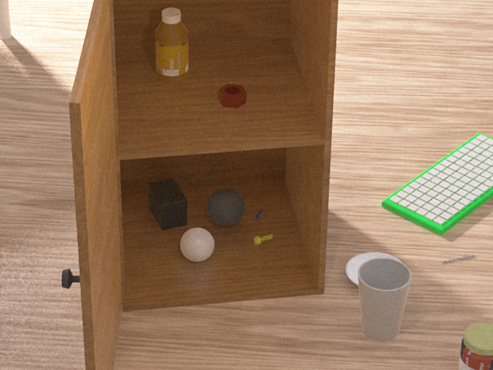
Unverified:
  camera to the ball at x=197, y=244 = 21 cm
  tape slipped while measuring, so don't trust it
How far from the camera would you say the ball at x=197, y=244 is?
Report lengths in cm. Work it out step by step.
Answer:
Real span ≈ 5.5 cm
Edges: (180, 244), (214, 244)
Span in the image = 214 - 180 = 34 px
Focal length ≈ 1600 px
Distance from the camera = focal length × real span / span in the image = 1600 × 5.5 / 34 = 258.8 cm
